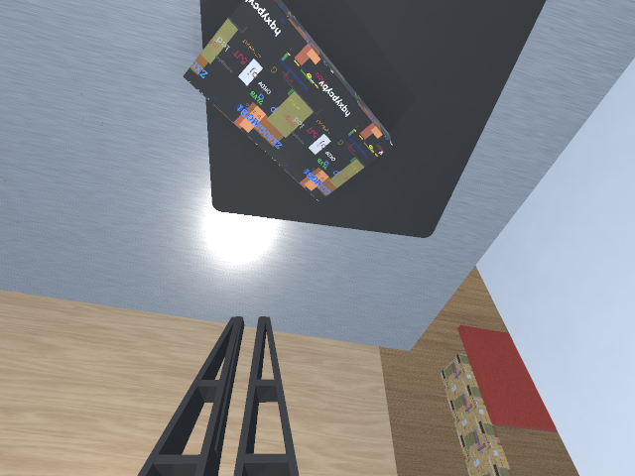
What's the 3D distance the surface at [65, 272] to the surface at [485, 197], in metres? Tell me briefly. I get 0.548 meters.
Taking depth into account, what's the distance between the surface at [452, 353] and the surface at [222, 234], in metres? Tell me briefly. 1.995 meters or so.
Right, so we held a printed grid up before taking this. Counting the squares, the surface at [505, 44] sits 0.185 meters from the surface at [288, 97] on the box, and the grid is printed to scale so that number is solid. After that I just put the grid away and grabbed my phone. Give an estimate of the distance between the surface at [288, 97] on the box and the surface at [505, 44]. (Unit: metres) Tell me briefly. I'll go with the given 0.185 meters.
